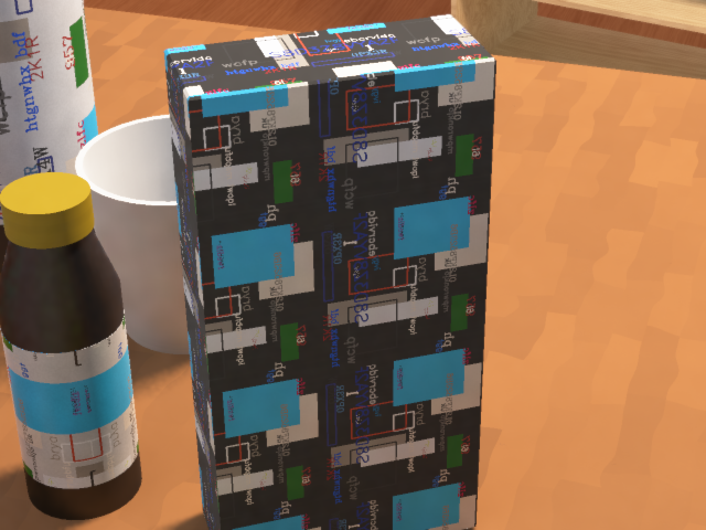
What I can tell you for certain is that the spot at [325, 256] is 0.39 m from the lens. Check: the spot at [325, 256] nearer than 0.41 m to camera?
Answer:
Yes.
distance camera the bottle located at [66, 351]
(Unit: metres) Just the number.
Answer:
0.43
